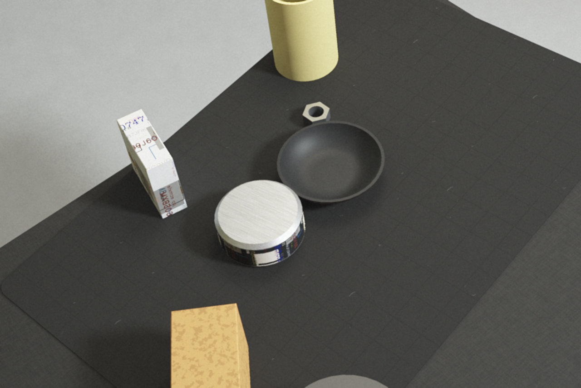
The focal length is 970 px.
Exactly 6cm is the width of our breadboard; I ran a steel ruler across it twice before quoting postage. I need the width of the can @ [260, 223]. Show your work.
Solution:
Distance ≈ 92.4 cm
Endpoints: (217, 234), (302, 212)
Apparent span = √((302 − 217)² + (234 − 212)²) = 88 px
Real span = distance × apparent span / focal length = 92.4 × 88 / 970 = 8.4 cm
